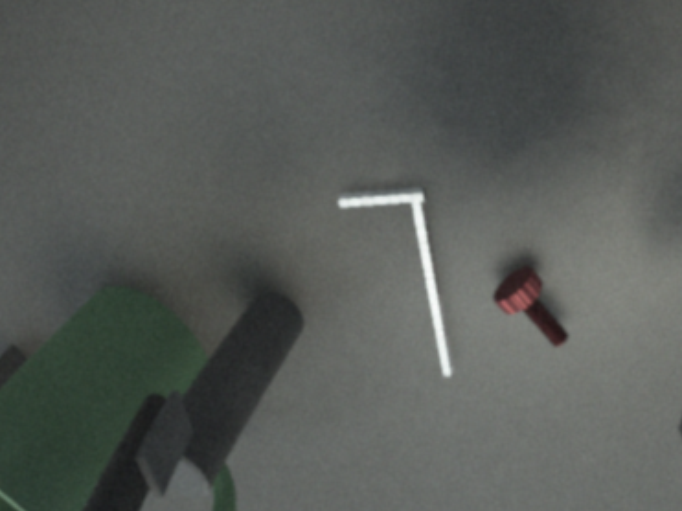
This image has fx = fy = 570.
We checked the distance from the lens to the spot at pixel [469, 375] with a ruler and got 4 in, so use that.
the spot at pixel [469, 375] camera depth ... 4 in
